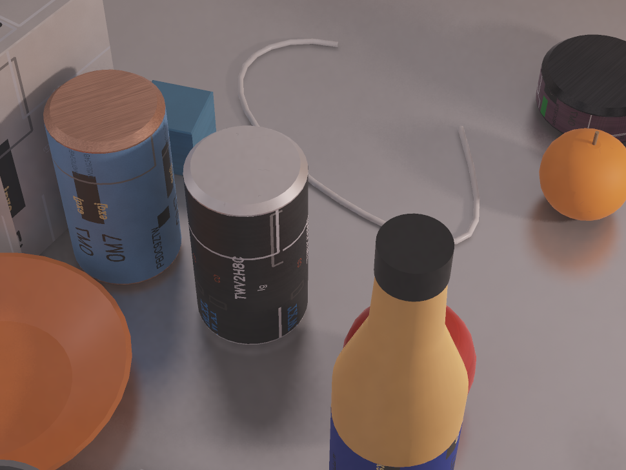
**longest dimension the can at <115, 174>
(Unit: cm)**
13.2

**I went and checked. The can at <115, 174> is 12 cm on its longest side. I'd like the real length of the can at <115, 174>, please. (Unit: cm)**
12

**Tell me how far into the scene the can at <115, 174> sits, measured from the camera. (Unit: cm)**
58

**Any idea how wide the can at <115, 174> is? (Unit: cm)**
5.9

